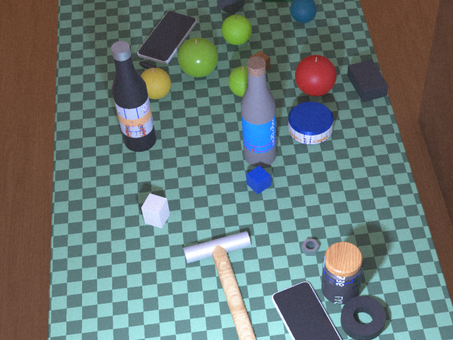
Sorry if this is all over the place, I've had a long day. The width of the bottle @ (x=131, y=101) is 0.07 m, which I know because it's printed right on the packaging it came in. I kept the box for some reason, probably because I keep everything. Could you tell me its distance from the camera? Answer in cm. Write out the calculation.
True size = 7.0 cm (as stated)
Edge pixels: (114, 99), (147, 93)
Apparent size = √((147 − 114)² + (99 − 93)²) = 34 px
Focal length ≈ 820 px
Distance from the camera = focal length × true size ÷ apparent size = 820 × 7.0 ÷ 34 = 168.8 cm
